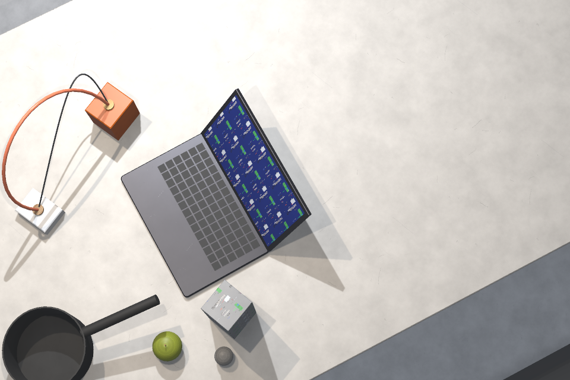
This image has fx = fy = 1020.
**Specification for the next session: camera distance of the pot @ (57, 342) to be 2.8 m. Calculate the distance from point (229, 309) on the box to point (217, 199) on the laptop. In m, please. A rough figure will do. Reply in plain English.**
~0.3 m

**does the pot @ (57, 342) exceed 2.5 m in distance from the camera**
no

